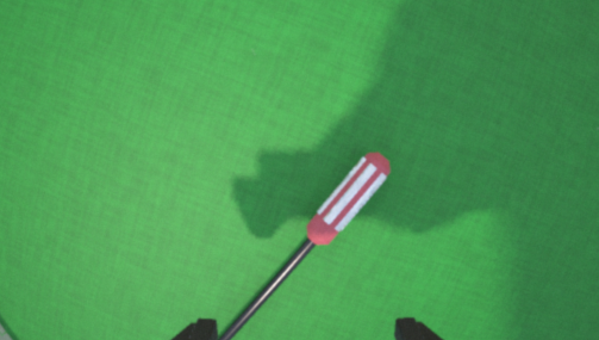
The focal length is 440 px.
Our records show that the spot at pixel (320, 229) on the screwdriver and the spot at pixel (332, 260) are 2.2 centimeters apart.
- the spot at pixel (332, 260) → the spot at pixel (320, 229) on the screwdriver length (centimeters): 2.2
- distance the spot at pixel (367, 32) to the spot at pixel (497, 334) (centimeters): 15.5
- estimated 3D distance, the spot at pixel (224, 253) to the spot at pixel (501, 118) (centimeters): 13
